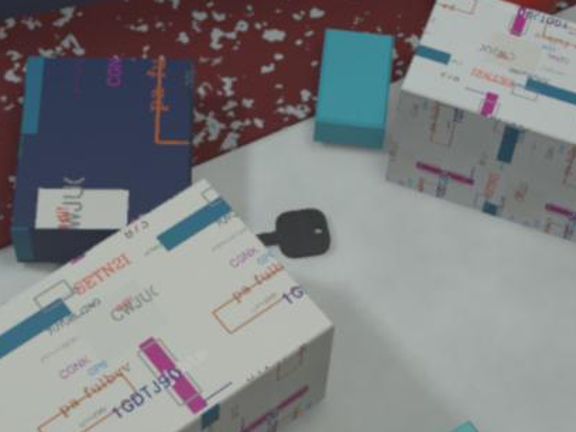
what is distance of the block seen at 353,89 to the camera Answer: 72.1 cm.
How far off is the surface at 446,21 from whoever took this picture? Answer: 67.9 cm.
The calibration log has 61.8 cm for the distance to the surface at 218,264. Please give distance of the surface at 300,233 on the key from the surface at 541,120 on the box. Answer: 11.9 cm.
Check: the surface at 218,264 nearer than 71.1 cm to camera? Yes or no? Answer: Yes.
